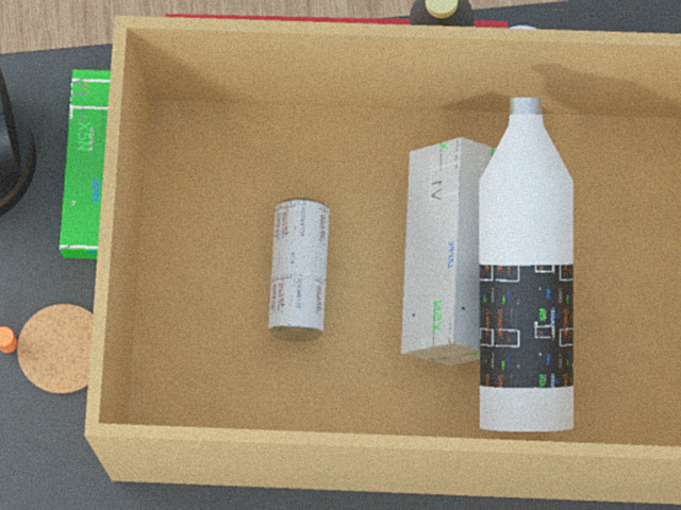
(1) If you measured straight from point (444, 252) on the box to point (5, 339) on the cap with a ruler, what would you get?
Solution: Approx. 44 cm
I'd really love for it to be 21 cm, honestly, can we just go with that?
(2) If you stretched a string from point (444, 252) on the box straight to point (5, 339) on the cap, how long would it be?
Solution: Approx. 44 cm
